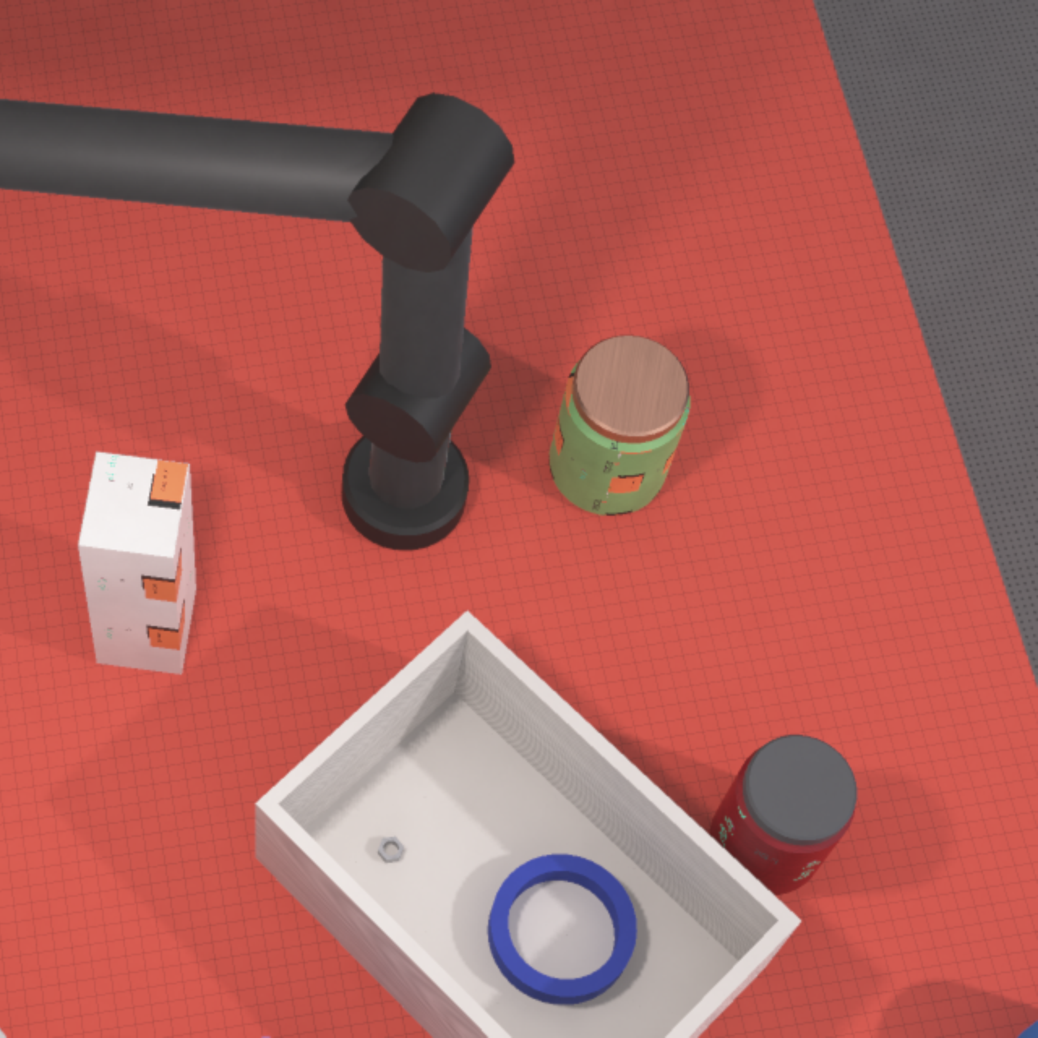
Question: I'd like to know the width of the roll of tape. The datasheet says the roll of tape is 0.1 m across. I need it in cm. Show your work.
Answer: Actual span = 10.0 cm (as stated)
Answer: 10.0 cm
